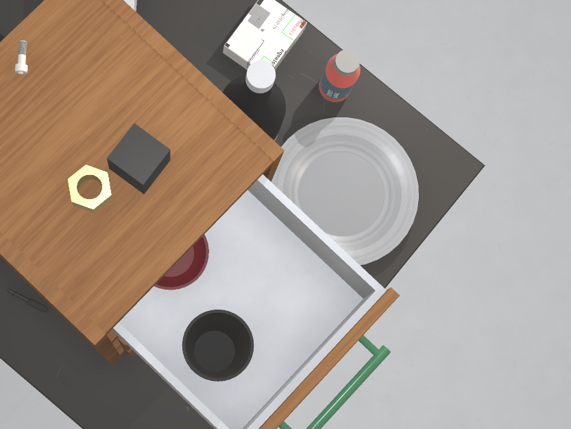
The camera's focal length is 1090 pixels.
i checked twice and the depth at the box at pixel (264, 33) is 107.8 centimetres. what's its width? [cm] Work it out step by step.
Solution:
Depth ≈ 107.8 cm (your figure)
Endpoints: (242, 21), (286, 53)
Size in the image = sqrt((286 - 242)^2 + (53 - 21)^2) = 54 px
Real size = depth * size in the image / focal length = 107.8 * 54 / 1090 = 5.3 cm
